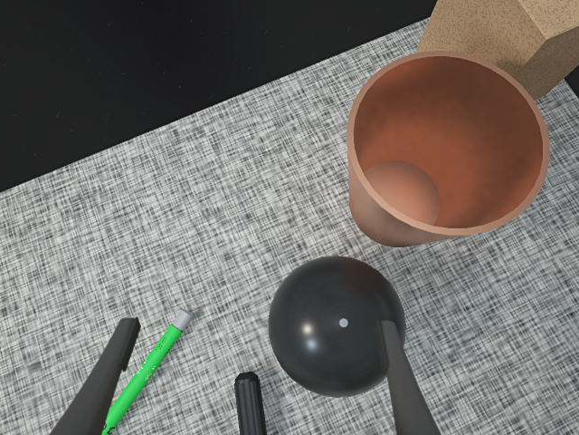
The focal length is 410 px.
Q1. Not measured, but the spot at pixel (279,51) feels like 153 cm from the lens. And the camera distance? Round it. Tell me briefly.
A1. The depth is 116 cm.

